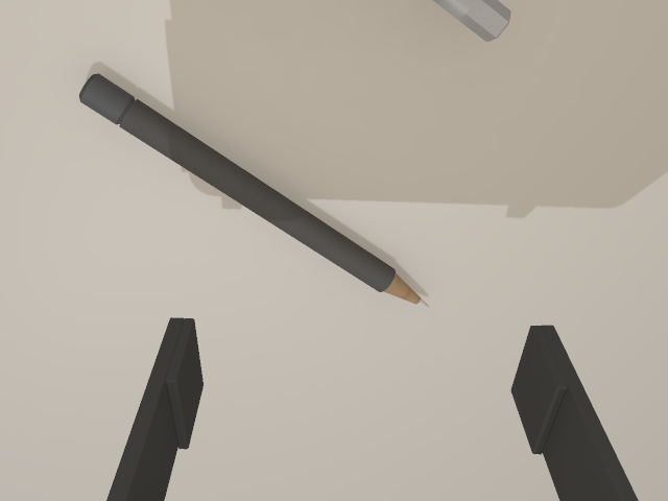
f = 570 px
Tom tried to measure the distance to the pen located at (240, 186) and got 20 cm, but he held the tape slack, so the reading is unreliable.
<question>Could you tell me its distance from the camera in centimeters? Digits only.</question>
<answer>16.2</answer>
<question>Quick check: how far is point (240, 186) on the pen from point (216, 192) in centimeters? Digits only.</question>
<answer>1.4</answer>
